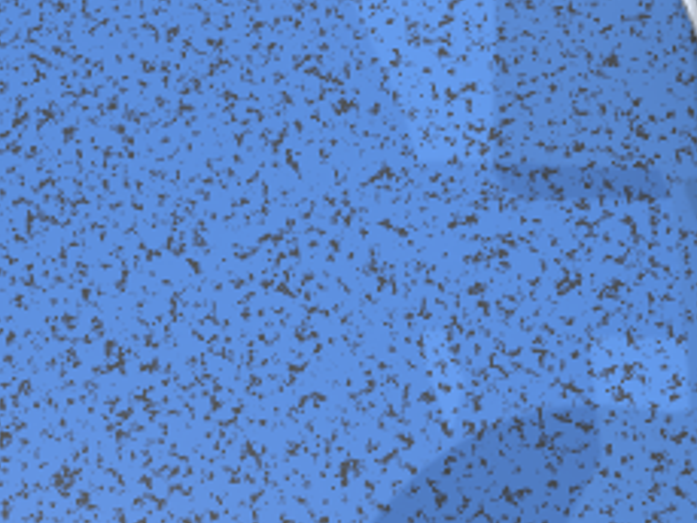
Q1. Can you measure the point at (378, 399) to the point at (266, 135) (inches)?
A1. ~1.5 in

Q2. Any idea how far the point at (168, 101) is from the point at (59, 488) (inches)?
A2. ~2.1 in

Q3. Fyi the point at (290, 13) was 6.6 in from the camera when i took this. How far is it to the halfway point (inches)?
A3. 3.3 in

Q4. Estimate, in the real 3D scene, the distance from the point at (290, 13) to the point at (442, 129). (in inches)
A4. ~1.1 in

